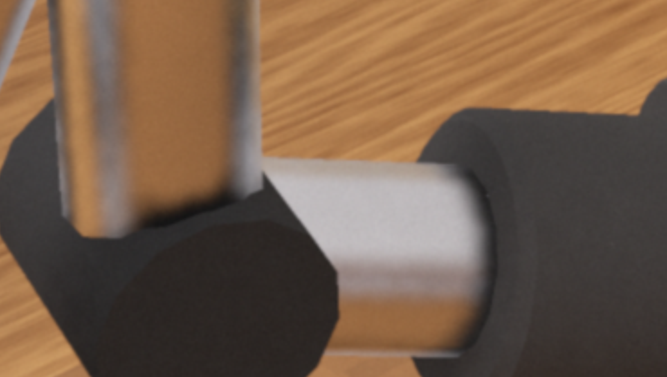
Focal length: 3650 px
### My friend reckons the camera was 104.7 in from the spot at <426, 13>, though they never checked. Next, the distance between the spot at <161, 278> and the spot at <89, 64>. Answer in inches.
Around 2.1 in, point to point.

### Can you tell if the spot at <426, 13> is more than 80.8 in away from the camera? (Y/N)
Y.

